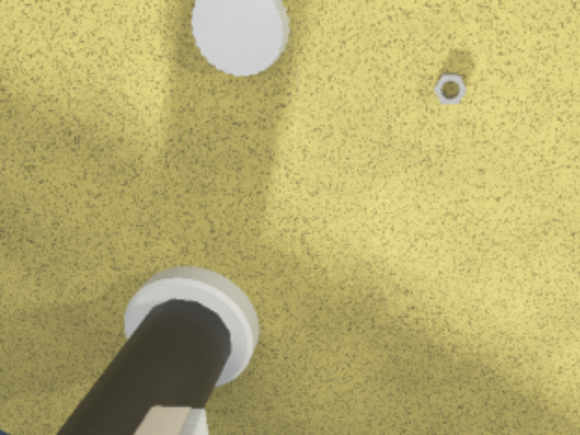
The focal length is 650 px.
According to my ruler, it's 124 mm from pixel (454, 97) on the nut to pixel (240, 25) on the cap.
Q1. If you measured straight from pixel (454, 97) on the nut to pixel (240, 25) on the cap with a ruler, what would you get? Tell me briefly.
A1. 124 mm

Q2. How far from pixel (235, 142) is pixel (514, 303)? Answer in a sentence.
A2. I get 208 mm.

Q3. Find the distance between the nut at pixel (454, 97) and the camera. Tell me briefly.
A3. 368 mm from the camera.

